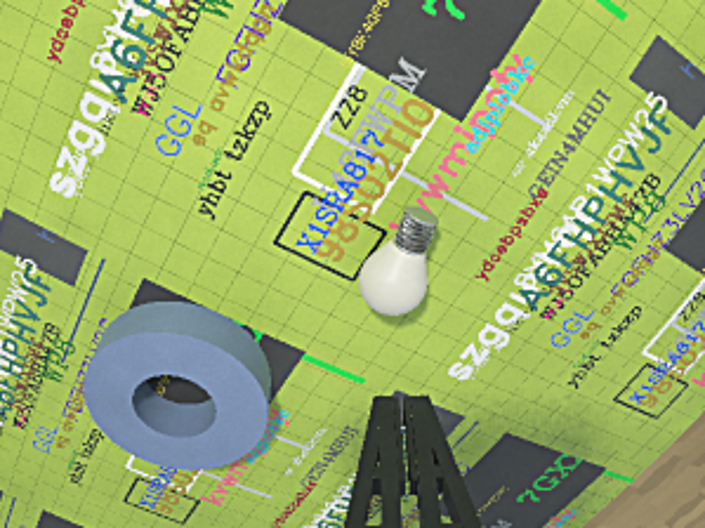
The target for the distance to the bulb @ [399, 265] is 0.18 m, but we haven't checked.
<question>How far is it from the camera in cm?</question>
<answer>20.5cm</answer>
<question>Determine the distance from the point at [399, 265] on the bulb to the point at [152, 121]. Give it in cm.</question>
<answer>9.1cm</answer>
